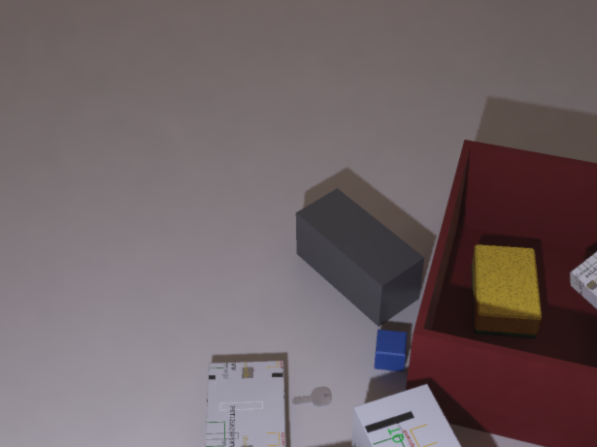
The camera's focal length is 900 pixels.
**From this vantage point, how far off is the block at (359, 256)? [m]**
~0.892 m

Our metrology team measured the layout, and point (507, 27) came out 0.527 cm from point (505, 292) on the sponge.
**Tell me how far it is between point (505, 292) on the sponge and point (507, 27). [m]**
I think there's been a mix-up: it looks like 0.527 m, not 0.527 cm.

